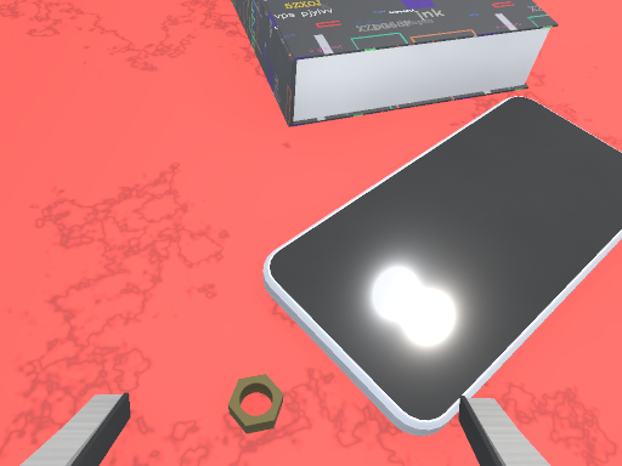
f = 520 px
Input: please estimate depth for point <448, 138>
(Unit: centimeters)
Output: 20.6 centimeters
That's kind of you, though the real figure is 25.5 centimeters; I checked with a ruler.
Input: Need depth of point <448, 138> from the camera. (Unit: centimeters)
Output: 25.5 centimeters
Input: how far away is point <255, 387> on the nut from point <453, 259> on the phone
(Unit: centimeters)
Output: 9.3 centimeters
